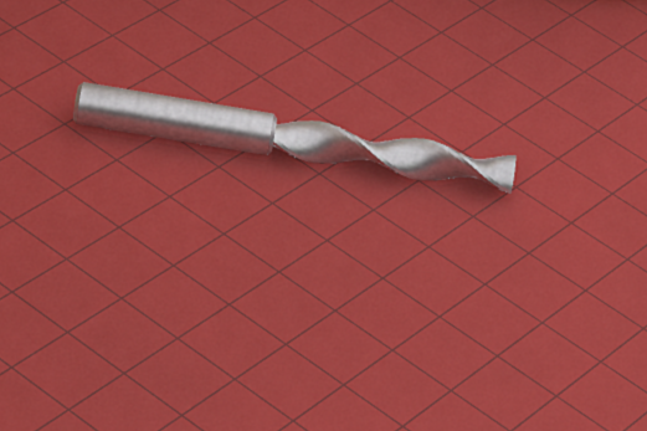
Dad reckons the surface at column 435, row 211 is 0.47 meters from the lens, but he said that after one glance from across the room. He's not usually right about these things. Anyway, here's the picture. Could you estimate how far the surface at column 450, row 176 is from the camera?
Roughly 0.555 meters from the viewpoint.
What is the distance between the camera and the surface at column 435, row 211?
Roughly 0.55 meters from the viewpoint.
